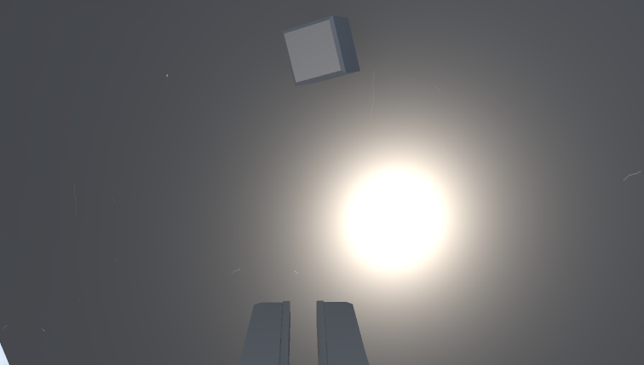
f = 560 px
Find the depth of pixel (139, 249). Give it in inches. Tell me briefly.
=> Around 10.9 inches.
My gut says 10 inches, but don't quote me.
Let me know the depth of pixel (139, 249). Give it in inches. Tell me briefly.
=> It's about 10.9 inches away.
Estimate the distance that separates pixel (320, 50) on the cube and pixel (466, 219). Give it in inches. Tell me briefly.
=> About 3.4 inches apart.
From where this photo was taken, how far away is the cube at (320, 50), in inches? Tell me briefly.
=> 7.9 inches, roughly.
